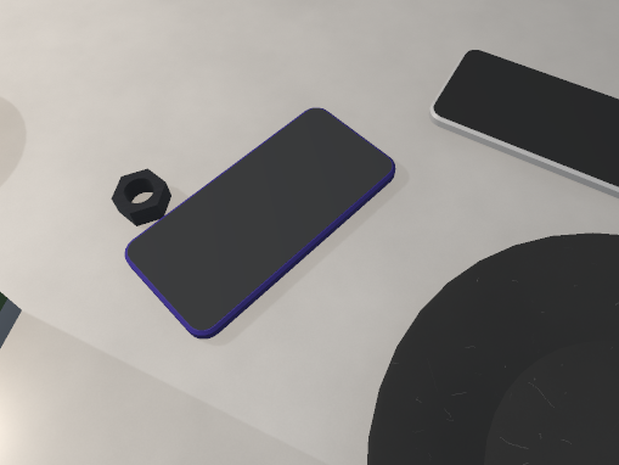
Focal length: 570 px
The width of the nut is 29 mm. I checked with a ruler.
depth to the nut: 323 mm
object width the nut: 29 mm
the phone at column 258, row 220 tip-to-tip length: 144 mm
